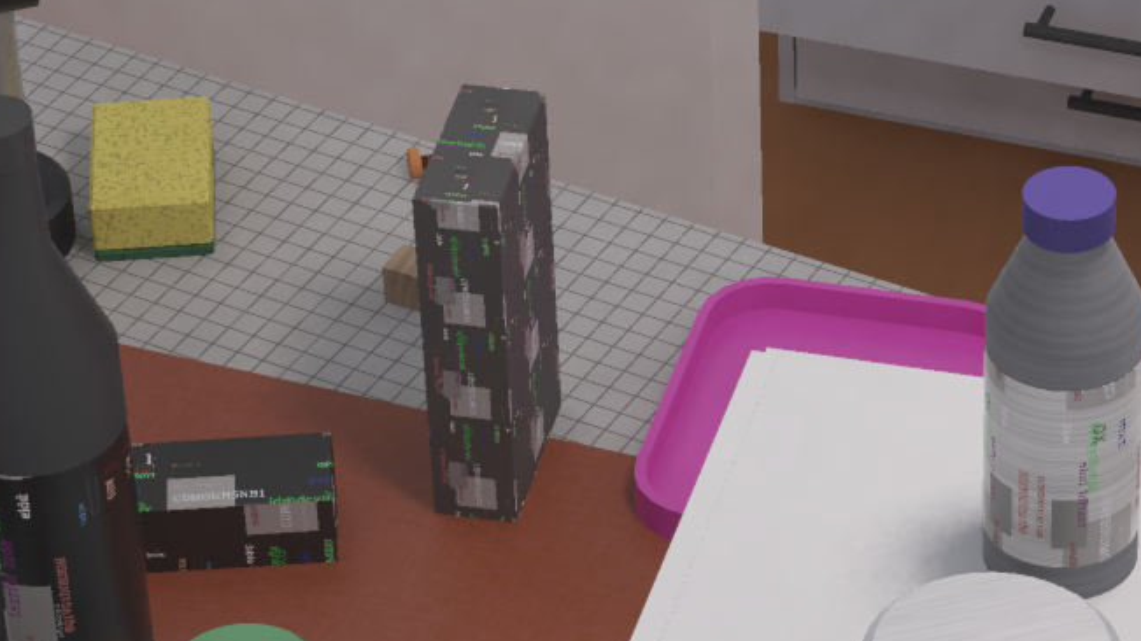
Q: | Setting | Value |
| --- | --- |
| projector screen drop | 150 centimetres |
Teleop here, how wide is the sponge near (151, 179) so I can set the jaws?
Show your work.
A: Depth ≈ 246.0 cm
Opposite edges: (90, 179), (212, 179)
Span in the image = 212 - 90 = 122 px
Focal length ≈ 5180 px
Real span = depth · span in the image / focal length = 246.0 · 122 / 5180 = 5.8 cm
